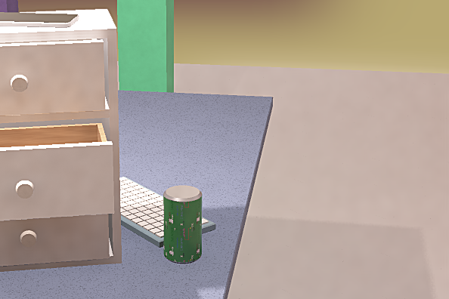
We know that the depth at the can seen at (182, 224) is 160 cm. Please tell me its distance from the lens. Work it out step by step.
Depth ≈ 160.0 cm (your figure)
Answer: 160.0 cm
